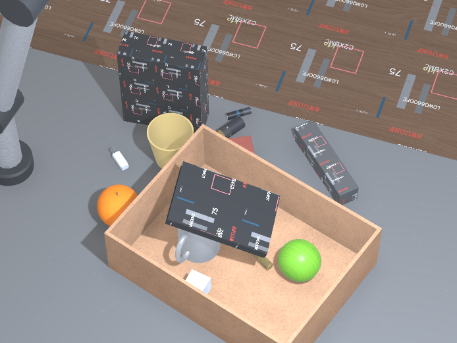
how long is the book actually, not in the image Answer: About 19 cm
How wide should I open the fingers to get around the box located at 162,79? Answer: About 17 cm
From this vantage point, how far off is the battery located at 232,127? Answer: About 296 cm
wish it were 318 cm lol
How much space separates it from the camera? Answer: About 296 cm
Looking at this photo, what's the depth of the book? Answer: About 273 cm
